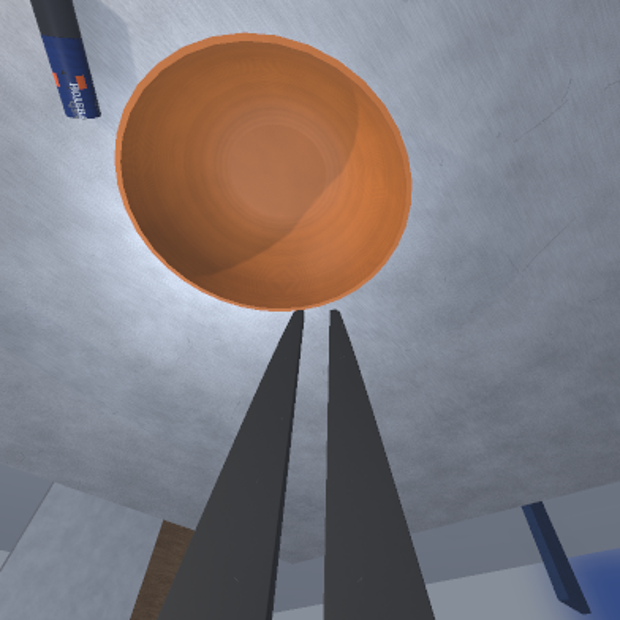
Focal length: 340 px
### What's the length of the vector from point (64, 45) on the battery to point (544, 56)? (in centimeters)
Approximately 26.7 centimetres.

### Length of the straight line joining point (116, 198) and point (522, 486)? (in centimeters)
Approximately 67.8 centimetres.

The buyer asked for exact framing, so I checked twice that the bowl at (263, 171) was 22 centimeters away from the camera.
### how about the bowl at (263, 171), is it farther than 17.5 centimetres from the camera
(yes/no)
Yes.

